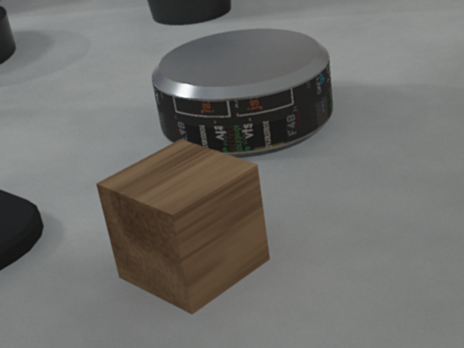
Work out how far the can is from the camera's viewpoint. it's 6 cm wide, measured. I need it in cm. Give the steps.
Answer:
Physical size ≈ 6.0 cm (your figure)
Endpoints: (157, 105), (331, 81)
Apparent size = √((331 − 157)² + (105 − 81)²) = 176 px
Focal length ≈ 830 px
Depth = focal length × physical size / apparent size = 830 × 6.0 / 176 = 28.3 cm
